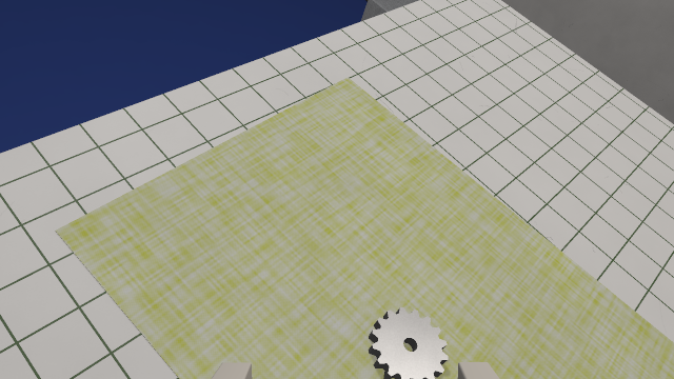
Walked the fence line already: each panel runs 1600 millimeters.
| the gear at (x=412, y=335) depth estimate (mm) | 282 |
